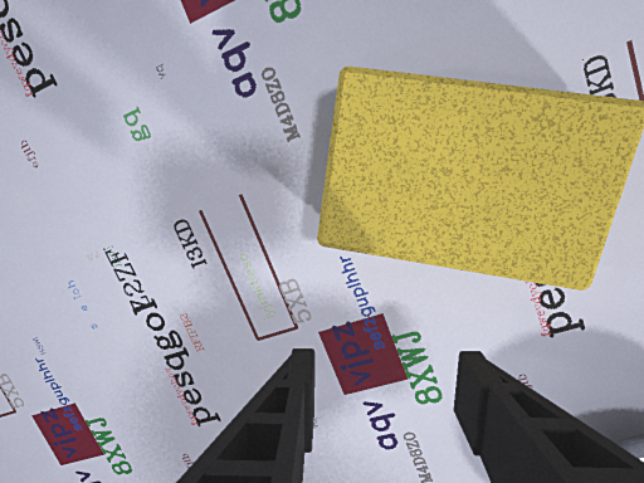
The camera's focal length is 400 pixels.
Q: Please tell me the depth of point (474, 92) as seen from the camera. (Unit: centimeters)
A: 11.3 cm
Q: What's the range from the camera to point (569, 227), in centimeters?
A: 11.8 cm
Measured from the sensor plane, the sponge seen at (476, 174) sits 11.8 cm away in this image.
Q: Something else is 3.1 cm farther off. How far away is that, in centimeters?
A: 14.9 cm
